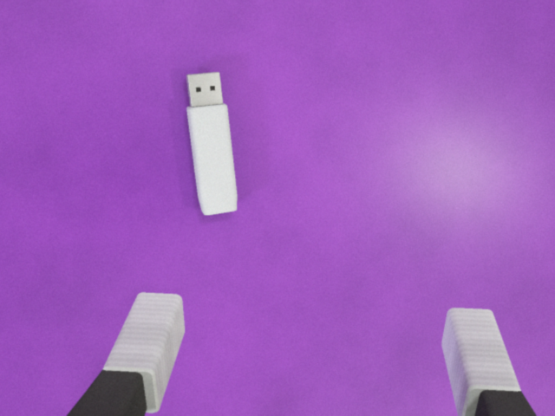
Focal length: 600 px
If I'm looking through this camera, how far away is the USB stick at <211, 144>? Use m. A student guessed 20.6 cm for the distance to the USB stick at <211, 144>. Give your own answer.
0.229 m.
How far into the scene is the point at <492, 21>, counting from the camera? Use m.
0.261 m.
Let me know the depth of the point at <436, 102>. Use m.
0.263 m.
